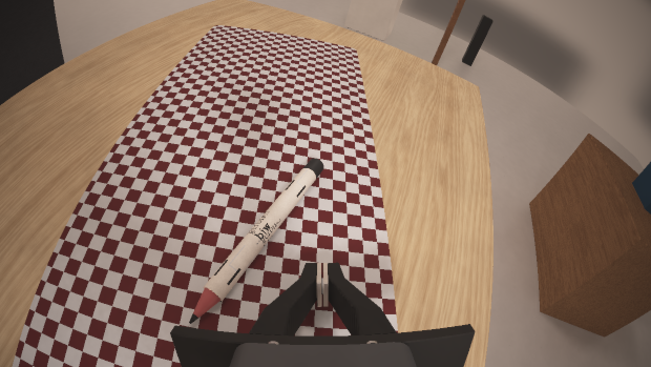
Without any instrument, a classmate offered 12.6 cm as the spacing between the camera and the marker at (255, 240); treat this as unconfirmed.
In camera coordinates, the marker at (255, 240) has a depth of 16.7 cm.
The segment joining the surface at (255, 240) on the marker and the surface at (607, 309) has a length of 150.1 cm.
